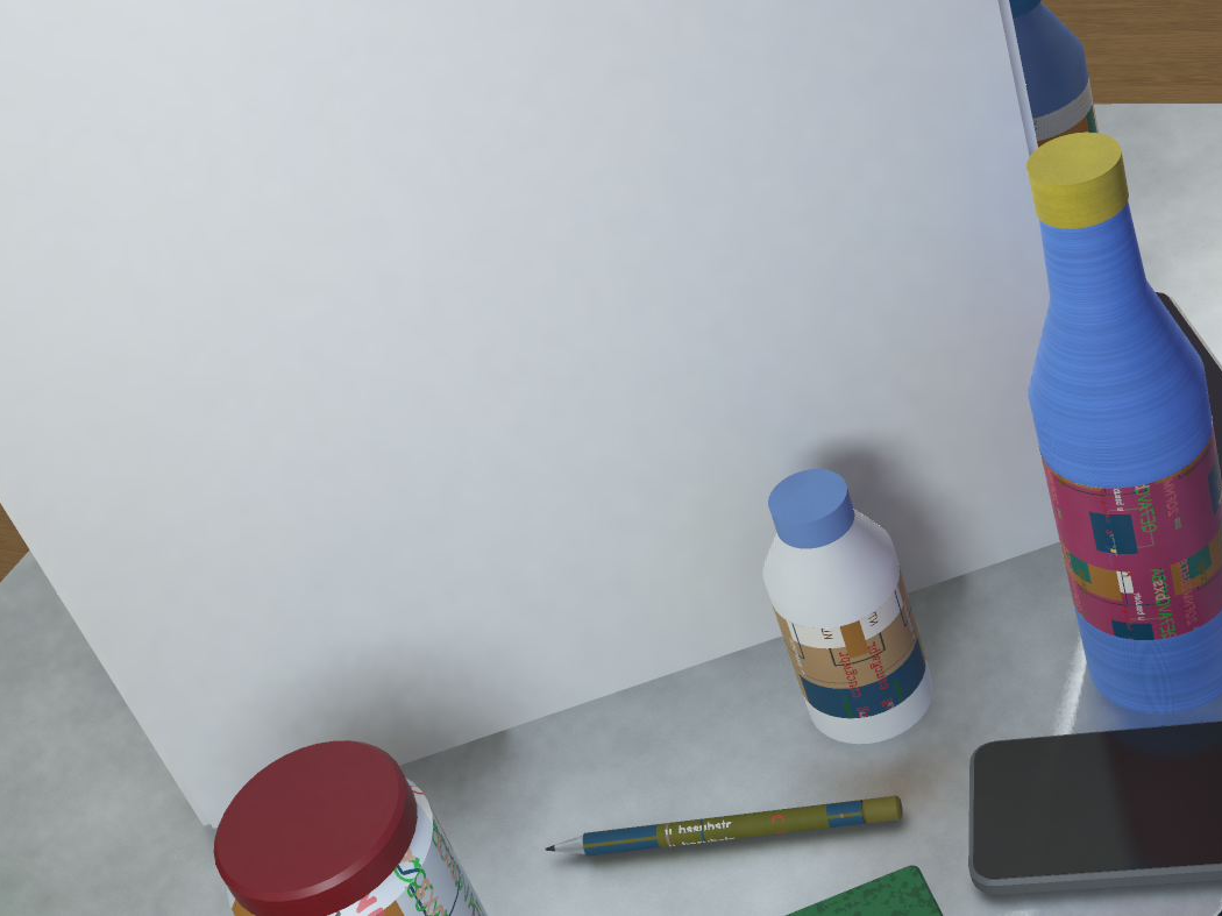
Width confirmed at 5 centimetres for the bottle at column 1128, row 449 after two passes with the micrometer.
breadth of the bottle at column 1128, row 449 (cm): 5
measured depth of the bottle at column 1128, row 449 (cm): 60
